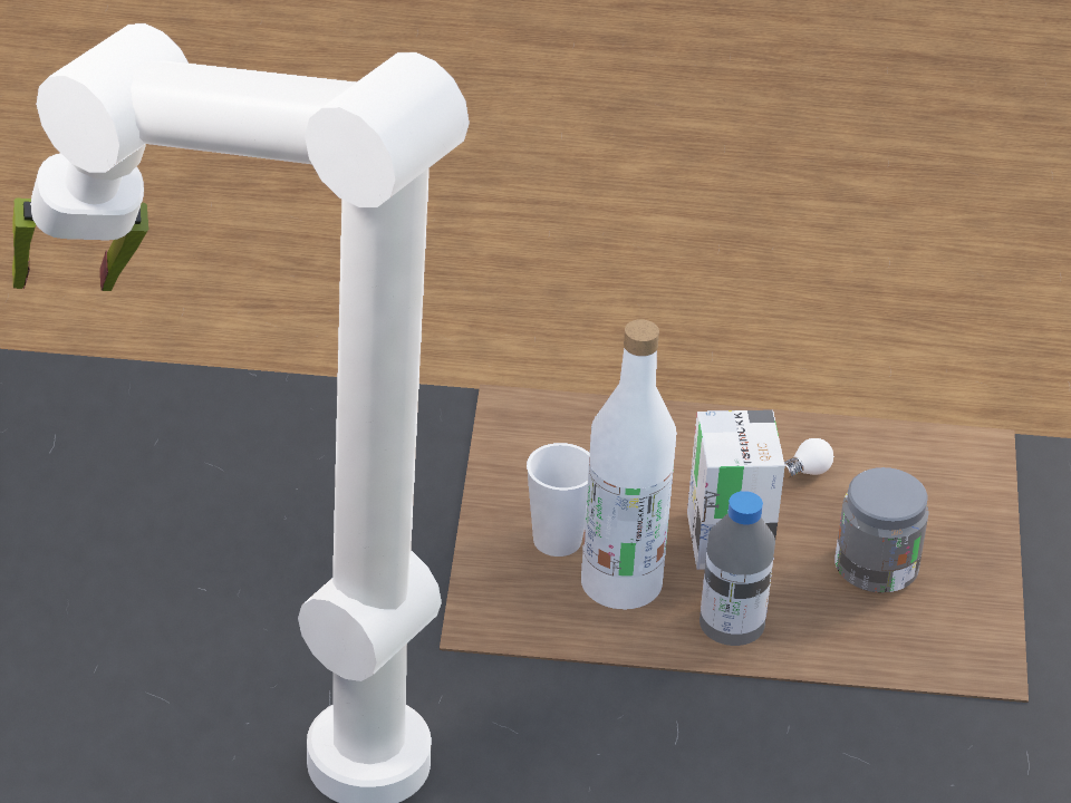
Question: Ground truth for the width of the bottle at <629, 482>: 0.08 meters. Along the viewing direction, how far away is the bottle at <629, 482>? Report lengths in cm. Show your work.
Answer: True span ≈ 8.0 cm (as stated)
Endpoints: (590, 460), (673, 467)
Apparent span = √((673 − 590)² + (467 − 460)²) = 83 px
Focal length ≈ 3060 px
Distance = focal length × true span ÷ apparent span = 3060 × 8.0 ÷ 83 = 294.9 cm
